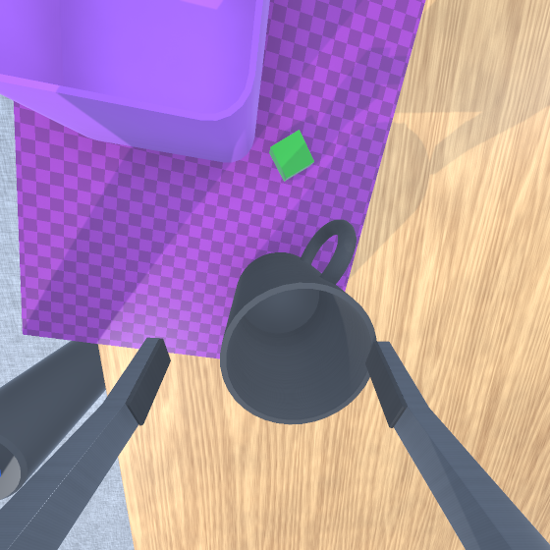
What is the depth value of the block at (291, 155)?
17.5 cm
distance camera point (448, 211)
21.3 cm
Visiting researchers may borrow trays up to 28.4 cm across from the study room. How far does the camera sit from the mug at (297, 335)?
21.1 cm
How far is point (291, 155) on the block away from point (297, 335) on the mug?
15 cm
